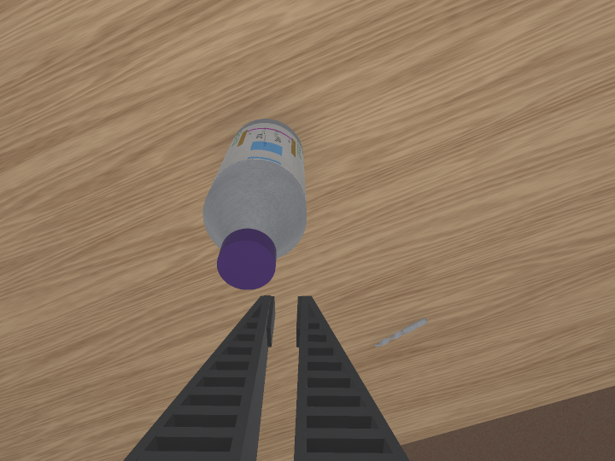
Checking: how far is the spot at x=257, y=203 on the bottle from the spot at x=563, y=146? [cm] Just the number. 30.2
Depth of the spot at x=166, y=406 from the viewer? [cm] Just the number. 52.6
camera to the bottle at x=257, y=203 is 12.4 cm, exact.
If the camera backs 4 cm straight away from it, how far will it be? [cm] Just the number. 16.4
